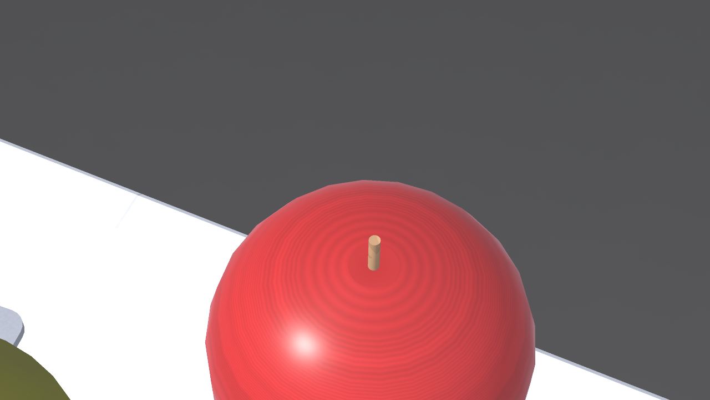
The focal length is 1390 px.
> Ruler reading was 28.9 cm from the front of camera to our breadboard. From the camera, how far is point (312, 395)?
29.4 cm
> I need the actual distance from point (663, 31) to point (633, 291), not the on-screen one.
29.6 cm
